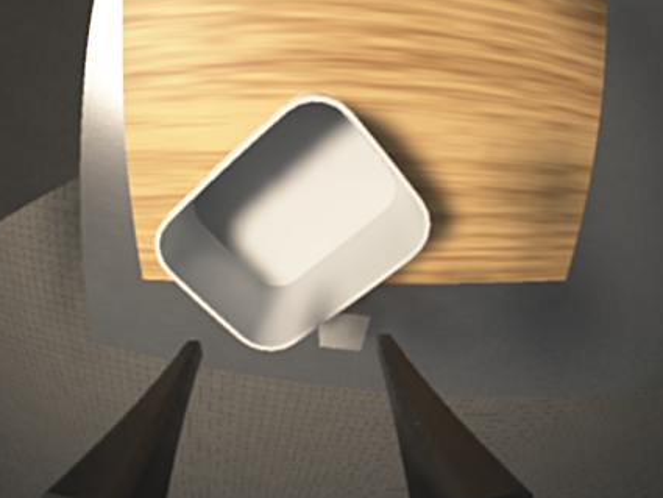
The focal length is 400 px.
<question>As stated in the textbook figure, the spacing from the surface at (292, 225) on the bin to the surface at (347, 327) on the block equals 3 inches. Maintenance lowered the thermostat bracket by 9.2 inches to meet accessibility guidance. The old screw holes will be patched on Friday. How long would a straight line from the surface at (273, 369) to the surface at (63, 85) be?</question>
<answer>23.9 inches</answer>
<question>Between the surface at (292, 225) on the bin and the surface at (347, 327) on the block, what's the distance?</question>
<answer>3 inches</answer>
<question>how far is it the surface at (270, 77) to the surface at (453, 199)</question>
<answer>5.6 inches</answer>
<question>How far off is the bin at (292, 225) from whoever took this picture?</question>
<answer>10.3 inches</answer>
